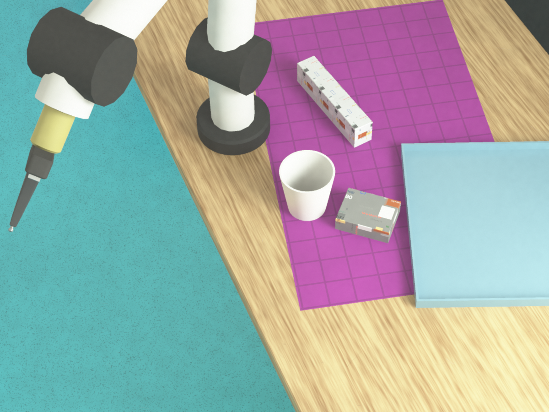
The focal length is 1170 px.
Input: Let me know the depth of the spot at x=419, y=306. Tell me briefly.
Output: 1.76 m or so.
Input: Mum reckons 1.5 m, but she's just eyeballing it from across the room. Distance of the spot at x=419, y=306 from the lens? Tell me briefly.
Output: Depth: 1.76 m.
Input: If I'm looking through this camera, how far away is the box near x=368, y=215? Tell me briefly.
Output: Roughly 1.83 m from the viewpoint.
